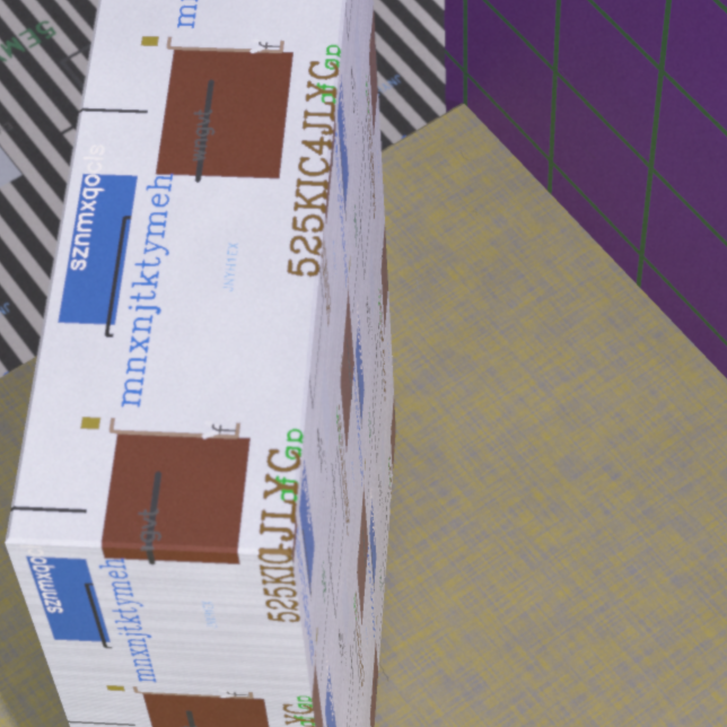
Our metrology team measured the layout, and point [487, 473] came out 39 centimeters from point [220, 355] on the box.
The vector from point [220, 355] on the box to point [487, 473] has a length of 39 centimeters.
